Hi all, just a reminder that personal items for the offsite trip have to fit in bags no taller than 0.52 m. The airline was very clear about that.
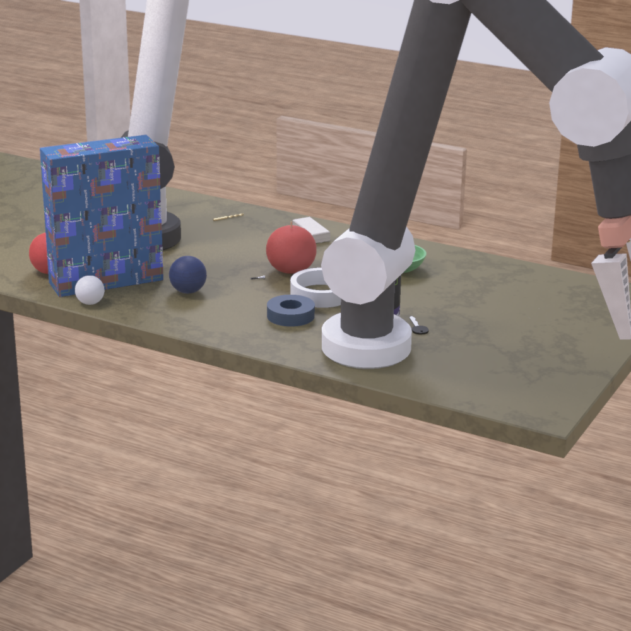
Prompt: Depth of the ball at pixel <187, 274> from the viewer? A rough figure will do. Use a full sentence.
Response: The range from the camera to the ball at pixel <187, 274> is 2.2 m.

